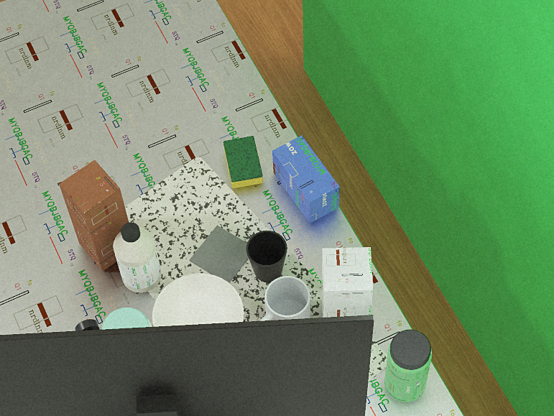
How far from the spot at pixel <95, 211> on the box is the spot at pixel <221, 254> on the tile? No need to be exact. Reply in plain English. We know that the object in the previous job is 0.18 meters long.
Looks like 0.3 meters.

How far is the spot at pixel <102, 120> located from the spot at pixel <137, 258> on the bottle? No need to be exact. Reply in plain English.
~0.4 meters

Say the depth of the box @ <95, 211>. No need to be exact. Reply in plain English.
Its depth is about 2 meters.

